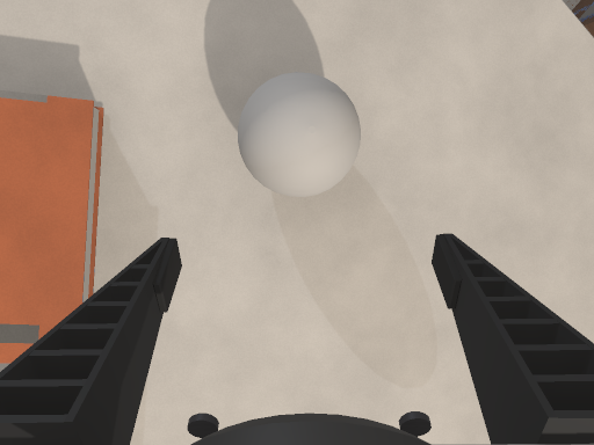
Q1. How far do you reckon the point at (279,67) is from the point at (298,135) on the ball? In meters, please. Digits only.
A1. 0.069

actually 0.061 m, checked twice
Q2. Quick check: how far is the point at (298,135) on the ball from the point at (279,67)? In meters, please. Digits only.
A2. 0.061

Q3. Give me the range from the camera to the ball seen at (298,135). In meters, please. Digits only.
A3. 0.174

